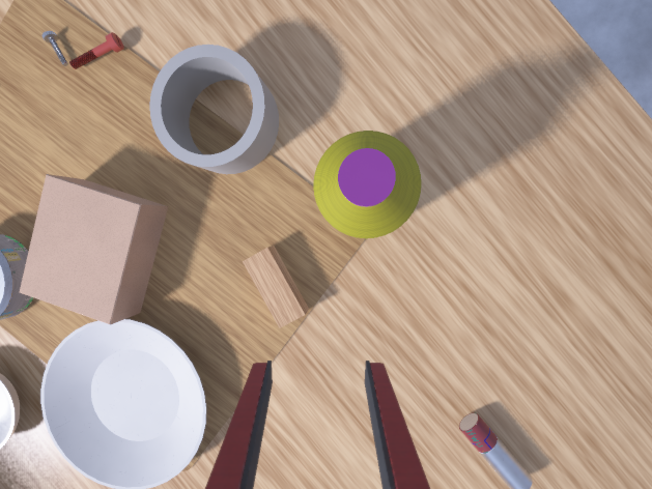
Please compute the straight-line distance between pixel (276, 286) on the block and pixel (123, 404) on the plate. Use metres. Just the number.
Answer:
0.203
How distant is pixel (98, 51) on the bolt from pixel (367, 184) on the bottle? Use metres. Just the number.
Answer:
0.308
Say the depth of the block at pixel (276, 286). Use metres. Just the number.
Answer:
0.326
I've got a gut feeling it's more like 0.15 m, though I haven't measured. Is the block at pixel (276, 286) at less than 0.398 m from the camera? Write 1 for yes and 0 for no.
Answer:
1
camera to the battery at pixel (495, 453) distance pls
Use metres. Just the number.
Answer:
0.317
